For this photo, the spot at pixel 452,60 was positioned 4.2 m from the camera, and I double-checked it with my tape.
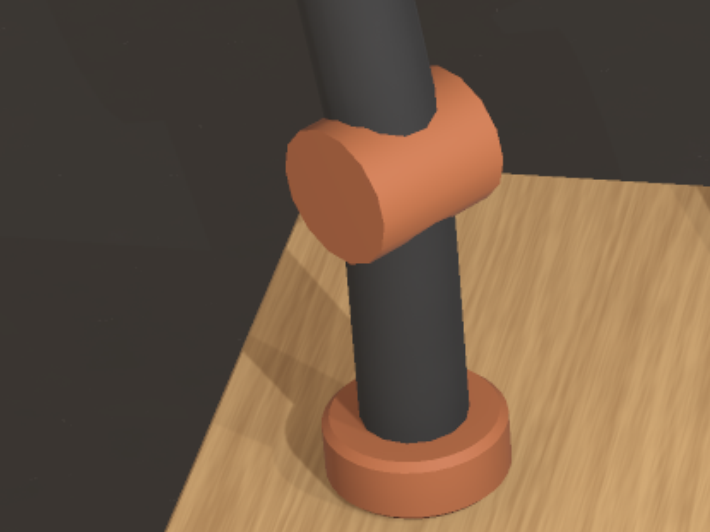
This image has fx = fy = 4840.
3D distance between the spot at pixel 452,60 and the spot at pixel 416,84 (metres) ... 1.9
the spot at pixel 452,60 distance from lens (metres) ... 4.2
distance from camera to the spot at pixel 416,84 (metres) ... 2.3
